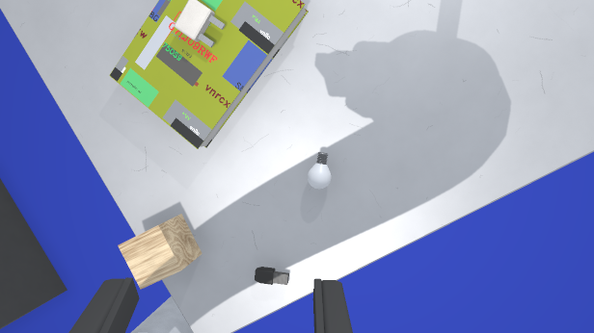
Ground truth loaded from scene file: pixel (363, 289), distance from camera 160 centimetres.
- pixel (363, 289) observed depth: 160 centimetres
